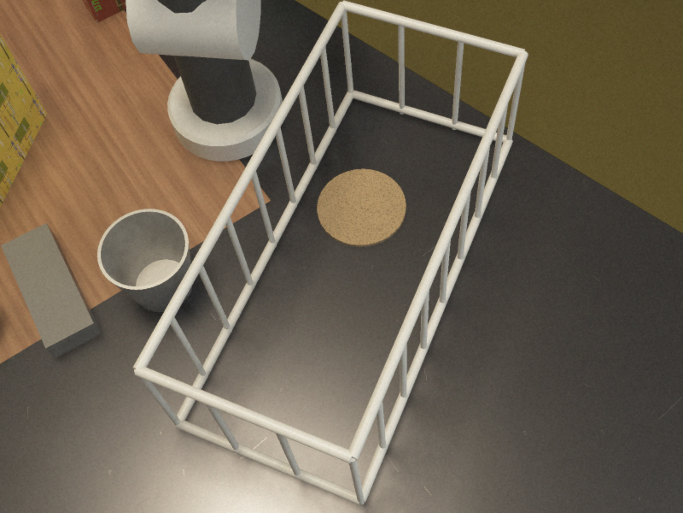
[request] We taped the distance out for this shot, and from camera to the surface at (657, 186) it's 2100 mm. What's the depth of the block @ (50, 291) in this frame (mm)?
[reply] 1024
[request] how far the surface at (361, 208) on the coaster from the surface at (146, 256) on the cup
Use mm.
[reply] 269
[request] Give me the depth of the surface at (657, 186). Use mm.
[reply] 2100
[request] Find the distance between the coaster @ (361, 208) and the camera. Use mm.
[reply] 1079
